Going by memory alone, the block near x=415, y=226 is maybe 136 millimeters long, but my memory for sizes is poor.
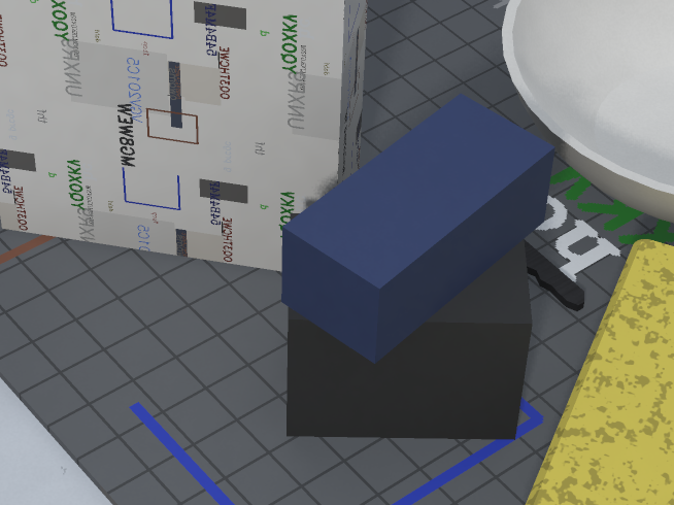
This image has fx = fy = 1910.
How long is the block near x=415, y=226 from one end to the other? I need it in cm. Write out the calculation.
Depth ≈ 45.5 cm
Edge pixels: (303, 316), (525, 130)
Apparent span = √((525 - 303)² + (316 - 130)²) = 290 px
Real span = depth × apparent span / focal length = 45.5 × 290 / 1910 = 6.9 cm
